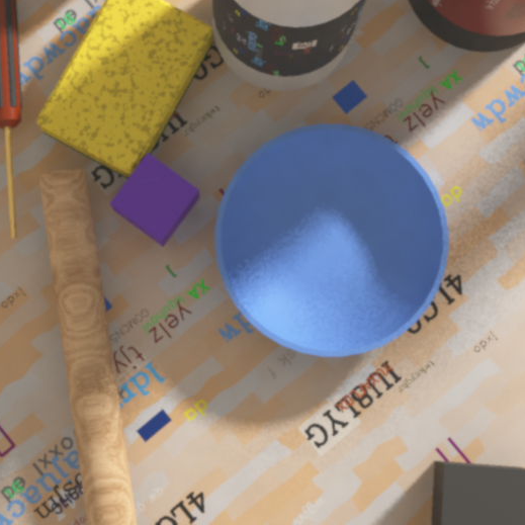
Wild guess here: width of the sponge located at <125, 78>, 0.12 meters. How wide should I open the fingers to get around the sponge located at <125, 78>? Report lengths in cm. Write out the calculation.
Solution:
Depth ~ 81.2 cm
Endpoints: (76, 50), (176, 107)
Size in pixels = sqrt((176 - 76)**2 + (107 - 50)**2) = 115 px
Focal length ~ 1550 px
Physical size = depth * size in pixels / focal length = 81.2 * 115 / 1550 = 6.0 cm
